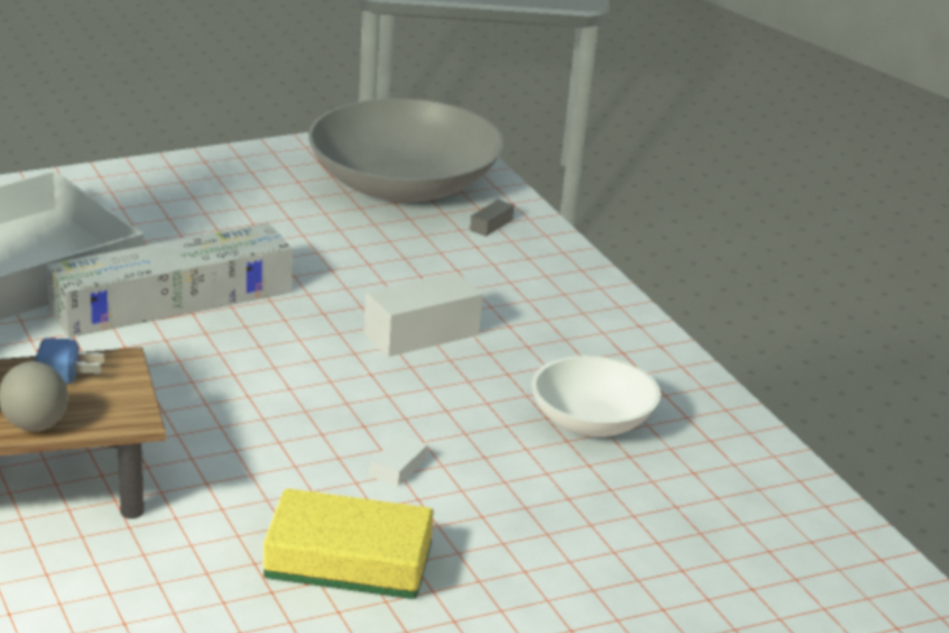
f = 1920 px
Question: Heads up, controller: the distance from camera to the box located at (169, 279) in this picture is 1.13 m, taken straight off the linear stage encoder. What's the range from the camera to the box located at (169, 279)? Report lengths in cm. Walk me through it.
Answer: Distance from the camera ~ 113.0 cm (as stated)
So the depth is 113.0 cm.
